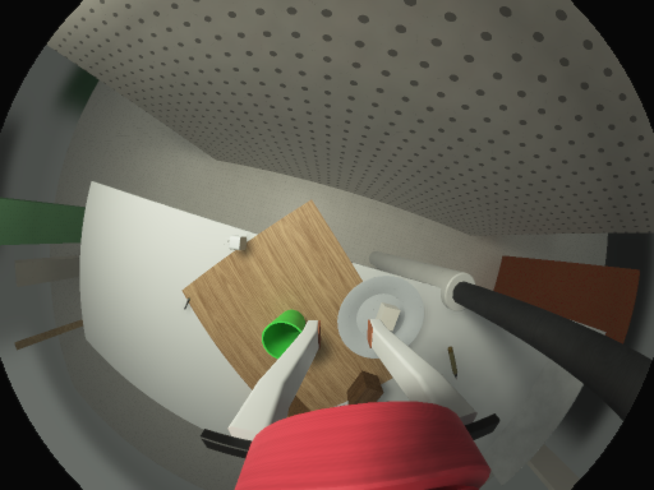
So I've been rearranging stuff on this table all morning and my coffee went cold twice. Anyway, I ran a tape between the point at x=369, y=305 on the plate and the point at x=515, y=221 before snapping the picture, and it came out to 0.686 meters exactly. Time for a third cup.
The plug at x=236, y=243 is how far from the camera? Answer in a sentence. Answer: The depth is 0.318 meters.
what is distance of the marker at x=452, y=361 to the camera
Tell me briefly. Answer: Depth: 0.34 meters.
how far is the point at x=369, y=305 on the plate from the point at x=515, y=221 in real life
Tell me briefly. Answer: 0.686 meters, going by the figure you gave.
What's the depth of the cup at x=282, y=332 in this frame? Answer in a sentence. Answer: The camera is 0.336 meters from the cup at x=282, y=332.
